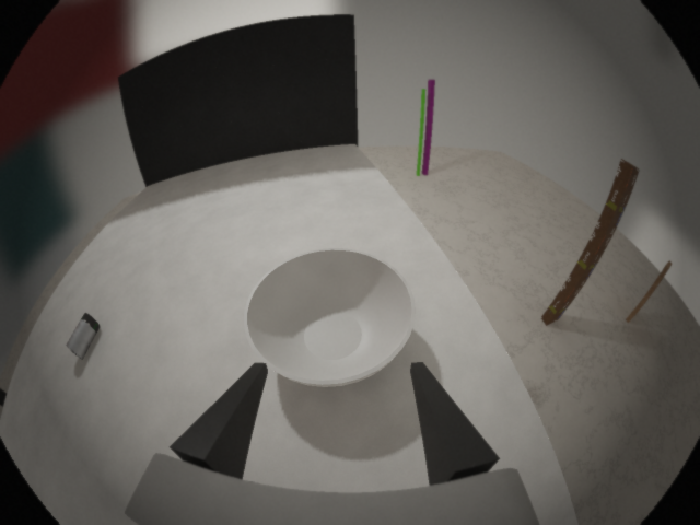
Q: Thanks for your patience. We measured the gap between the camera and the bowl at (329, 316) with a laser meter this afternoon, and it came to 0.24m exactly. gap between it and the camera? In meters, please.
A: 0.24 m
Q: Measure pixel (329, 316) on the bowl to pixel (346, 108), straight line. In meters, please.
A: 0.751 m
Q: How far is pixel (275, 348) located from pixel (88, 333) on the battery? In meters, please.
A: 0.299 m
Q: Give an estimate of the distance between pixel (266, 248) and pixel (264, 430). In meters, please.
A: 0.246 m
